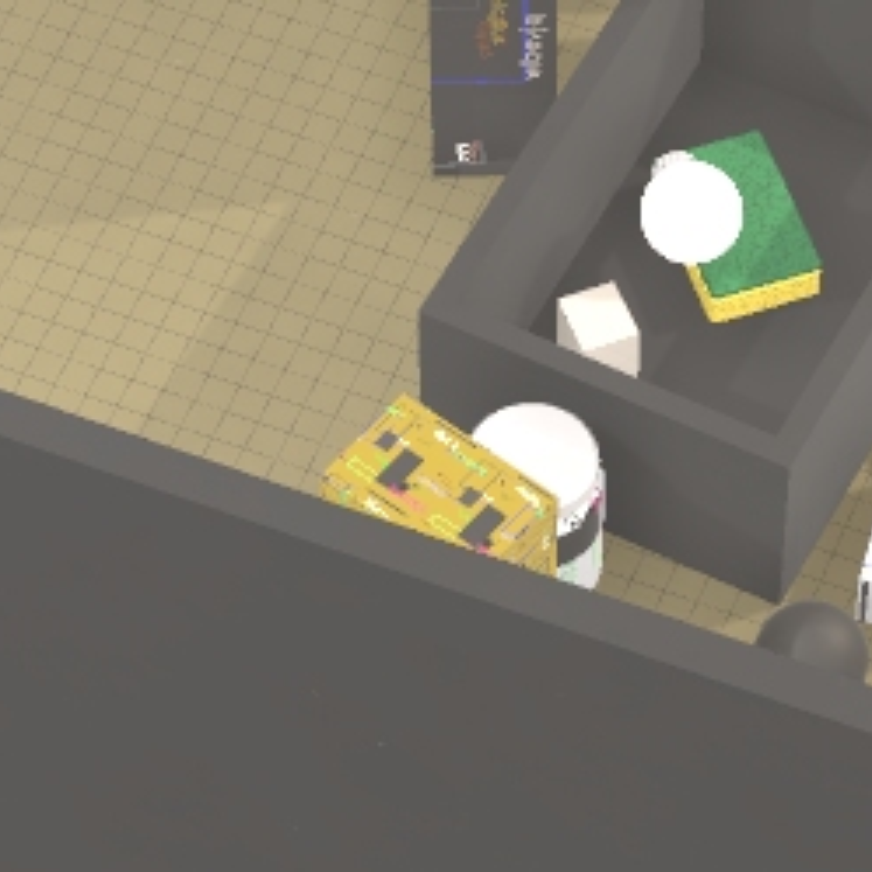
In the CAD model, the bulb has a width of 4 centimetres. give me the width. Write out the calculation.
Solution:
True size = 4.0 cm (given)
There's nothing to calculate: the width is 4.0 cm.
